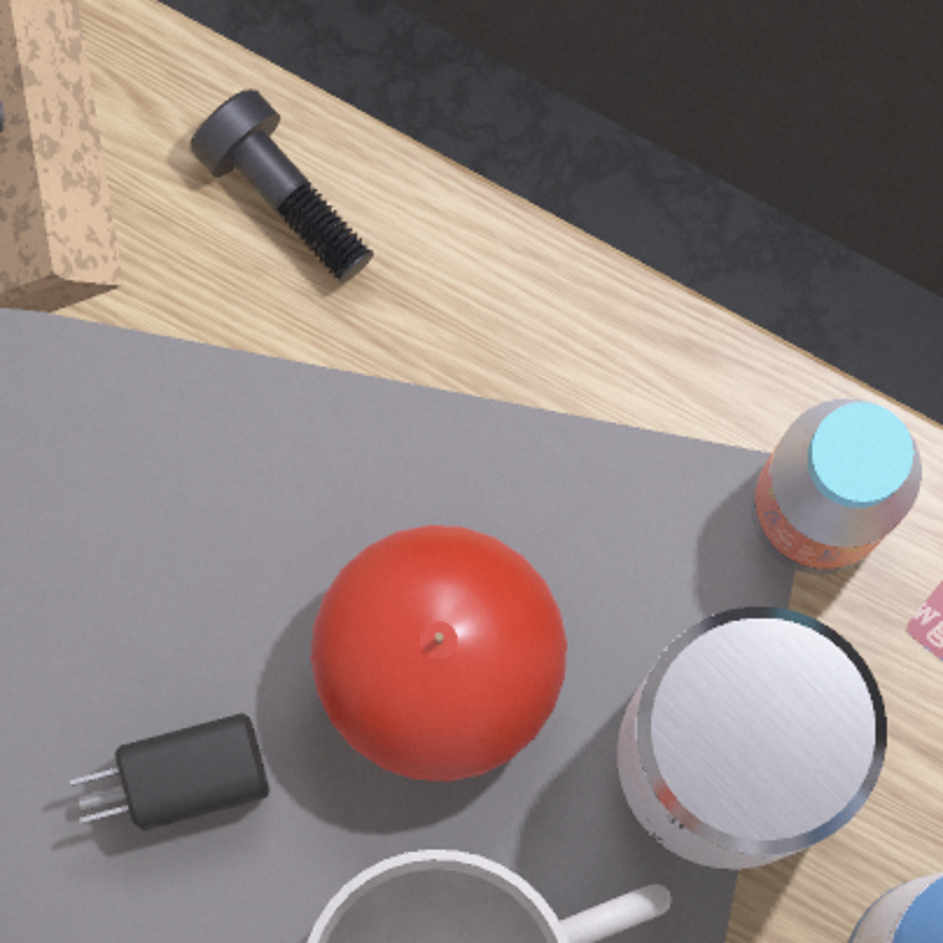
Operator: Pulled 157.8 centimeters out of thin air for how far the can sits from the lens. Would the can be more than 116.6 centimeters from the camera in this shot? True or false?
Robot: false
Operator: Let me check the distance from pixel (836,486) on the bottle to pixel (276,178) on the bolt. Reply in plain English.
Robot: A string stretched from pixel (836,486) on the bottle to pixel (276,178) on the bolt would measure 22.6 centimeters.
